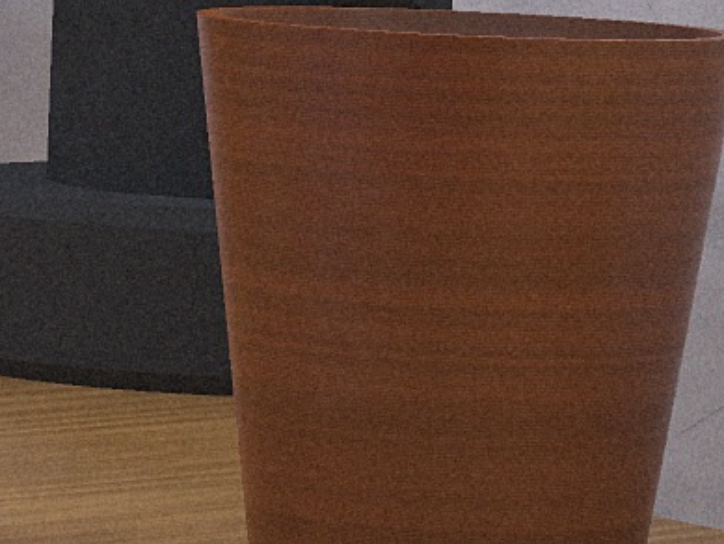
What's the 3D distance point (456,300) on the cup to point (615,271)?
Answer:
2.3 cm.
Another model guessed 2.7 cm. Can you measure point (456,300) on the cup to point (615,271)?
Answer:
2.3 cm.
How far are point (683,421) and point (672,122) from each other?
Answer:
14.3 cm.
